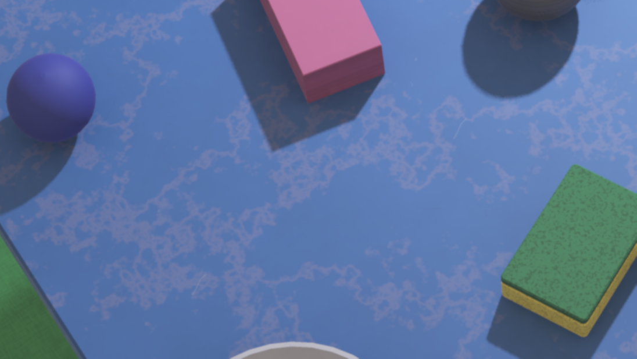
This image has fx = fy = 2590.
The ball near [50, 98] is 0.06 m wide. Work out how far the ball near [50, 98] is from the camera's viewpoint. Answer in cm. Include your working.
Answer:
Real span = 6.0 cm (your figure)
Edge pixels: (19, 66), (82, 129)
Span in the image = sqrt((82 - 19)**2 + (129 - 66)**2) = 89 px
Distance = focal length * real span / span in the image = 2590 * 6.0 / 89 = 174.6 cm
